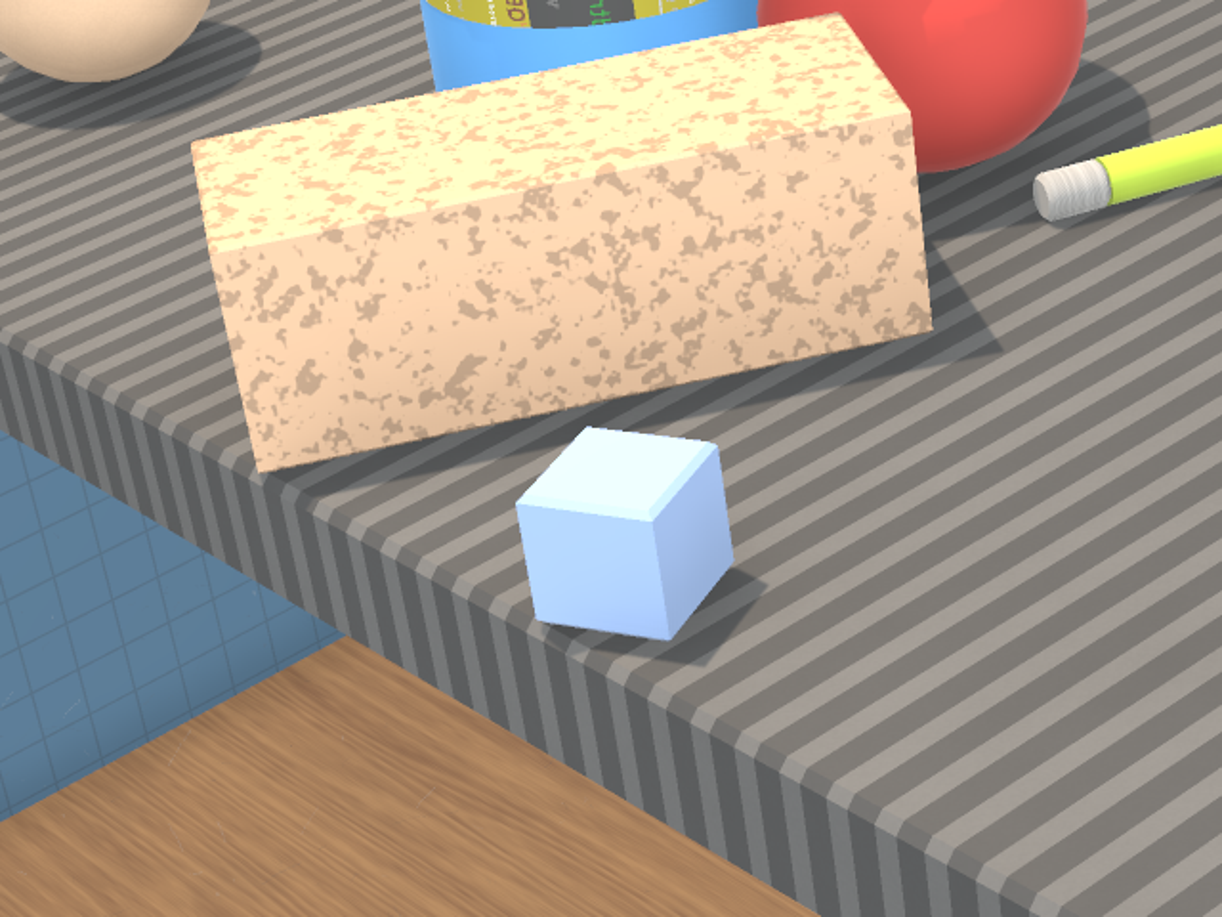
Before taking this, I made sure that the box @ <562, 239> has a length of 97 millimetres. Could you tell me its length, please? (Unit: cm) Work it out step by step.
True span ≈ 9.7 cm (as stated)
There's nothing to calculate: the length is 9.7 cm.
